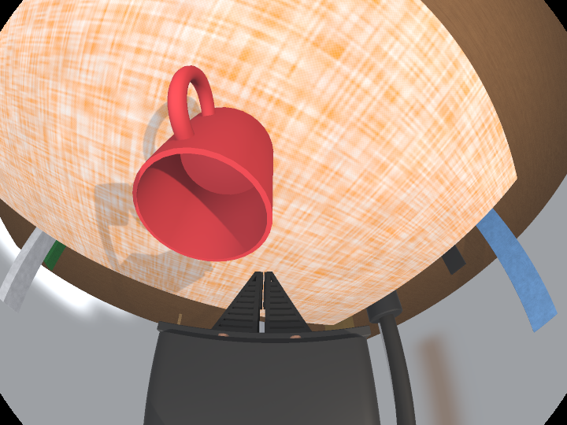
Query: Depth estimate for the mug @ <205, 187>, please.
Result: 7.4 inches
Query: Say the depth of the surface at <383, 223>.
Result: 9.3 inches
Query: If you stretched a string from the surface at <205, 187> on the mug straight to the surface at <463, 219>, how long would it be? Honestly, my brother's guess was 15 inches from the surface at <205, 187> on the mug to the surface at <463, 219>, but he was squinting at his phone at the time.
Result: 14.1 inches
